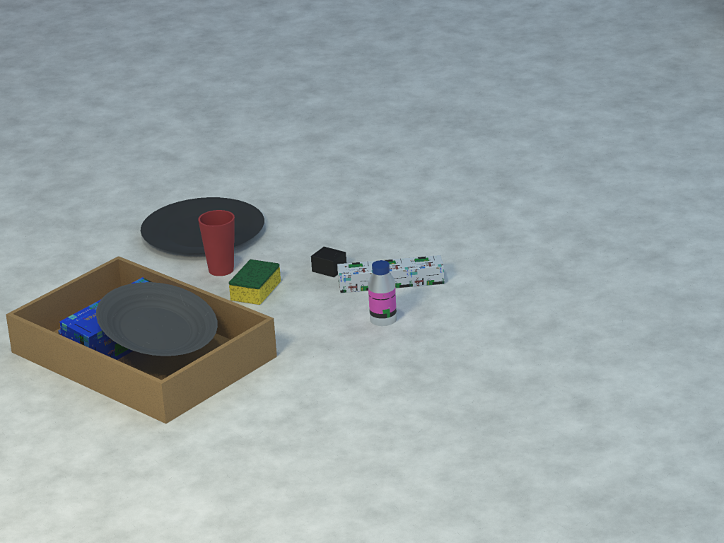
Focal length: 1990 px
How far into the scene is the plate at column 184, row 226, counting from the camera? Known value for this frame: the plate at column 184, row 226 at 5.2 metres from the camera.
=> 5.2 metres
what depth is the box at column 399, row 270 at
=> 4.83 metres
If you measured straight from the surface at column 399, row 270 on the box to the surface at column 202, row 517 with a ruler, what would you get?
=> 1.03 metres
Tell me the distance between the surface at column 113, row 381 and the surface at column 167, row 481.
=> 0.37 metres
